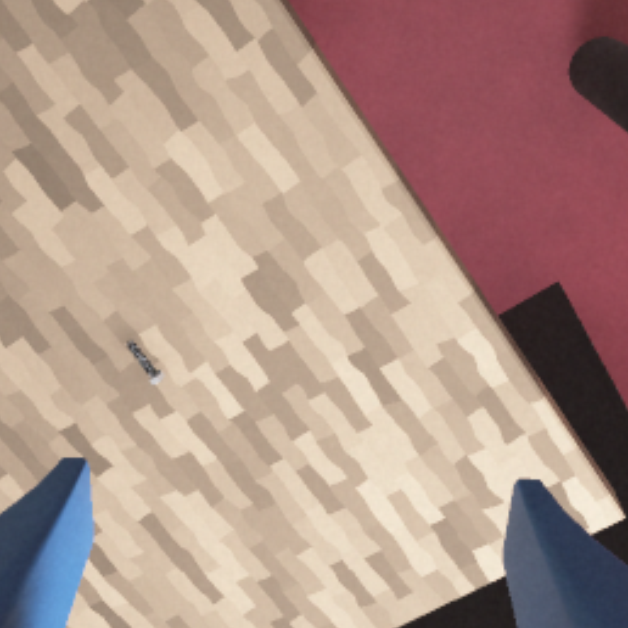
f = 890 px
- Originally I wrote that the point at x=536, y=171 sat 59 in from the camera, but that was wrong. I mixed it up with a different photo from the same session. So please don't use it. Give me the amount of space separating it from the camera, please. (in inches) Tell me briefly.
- Approximately 53.1 in.
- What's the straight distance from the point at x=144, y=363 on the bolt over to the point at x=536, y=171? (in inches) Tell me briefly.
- It's about 40.1 in.
